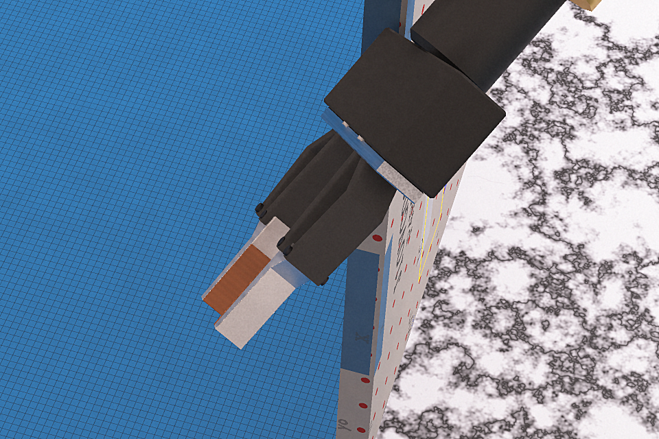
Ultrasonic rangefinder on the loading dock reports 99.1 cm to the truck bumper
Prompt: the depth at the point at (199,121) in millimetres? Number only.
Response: 2540

